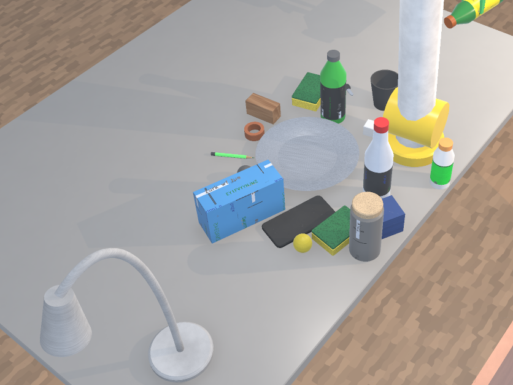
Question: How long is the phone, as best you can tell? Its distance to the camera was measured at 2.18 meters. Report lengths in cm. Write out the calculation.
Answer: Distance from the camera = 218.0 cm (from the question)
Opposite edges: (269, 237), (328, 205)
Size in the image = √((328 − 269)² + (237 − 205)²) = 67 px
Focal length ≈ 740 px
Actual size = distance from the camera × size in the image ÷ focal length = 218.0 × 67 ÷ 740 = 19.7 cm
